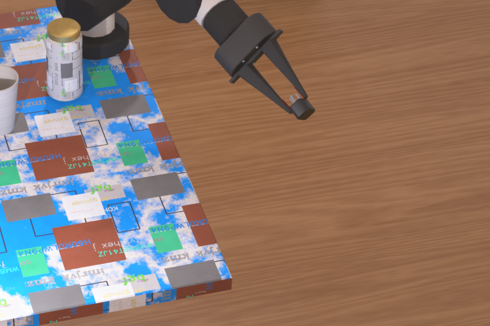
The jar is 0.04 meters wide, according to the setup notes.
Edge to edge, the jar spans 0.04 meters.
